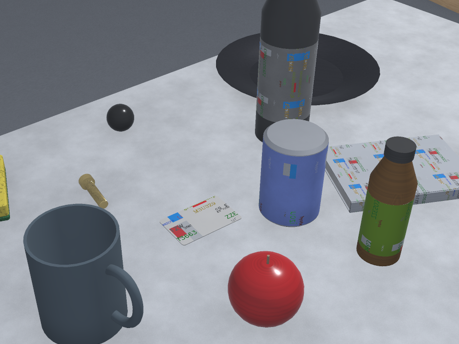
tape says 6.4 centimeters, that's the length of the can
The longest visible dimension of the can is 6.4 centimeters.
